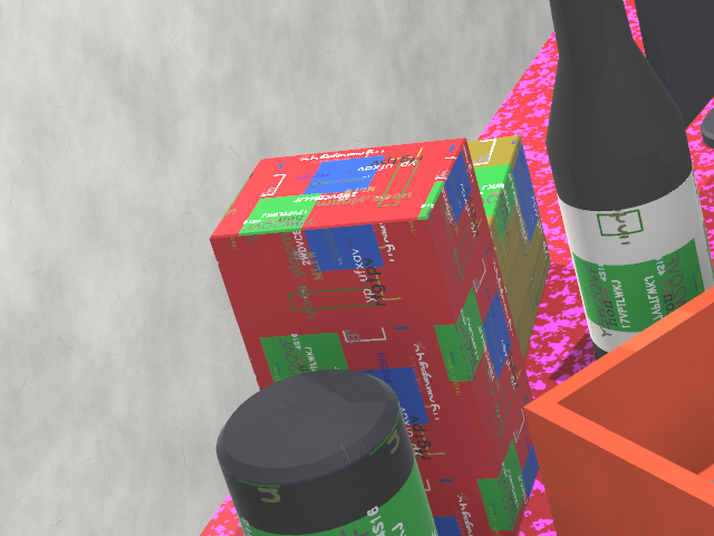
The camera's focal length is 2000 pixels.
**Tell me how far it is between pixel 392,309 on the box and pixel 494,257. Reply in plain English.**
Around 2.8in.

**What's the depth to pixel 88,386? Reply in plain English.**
I'd say 48.6in.

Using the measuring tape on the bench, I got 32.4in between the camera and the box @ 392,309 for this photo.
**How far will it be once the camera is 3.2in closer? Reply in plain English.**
That would be 29.2in.

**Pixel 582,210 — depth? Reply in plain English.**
34.2in from the camera.

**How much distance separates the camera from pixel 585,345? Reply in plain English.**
It's 39.1in away.

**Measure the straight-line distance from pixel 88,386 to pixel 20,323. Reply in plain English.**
Straight line: 3.2in.

